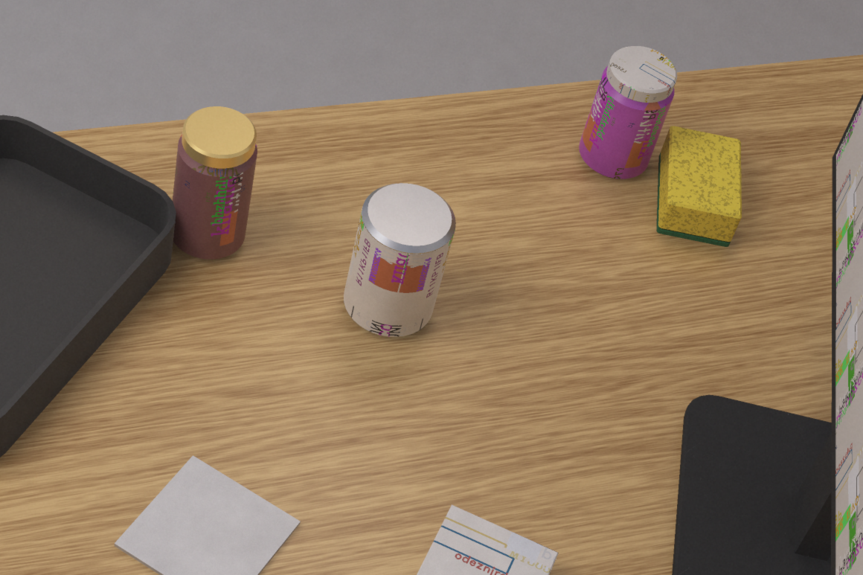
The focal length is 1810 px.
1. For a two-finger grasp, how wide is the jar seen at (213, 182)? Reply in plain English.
The jar seen at (213, 182): about 6 centimetres.
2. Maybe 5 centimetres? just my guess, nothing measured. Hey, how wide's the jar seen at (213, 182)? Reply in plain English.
6 centimetres, roughly.
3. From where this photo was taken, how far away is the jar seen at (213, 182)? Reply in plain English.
Close to 141 centimetres.
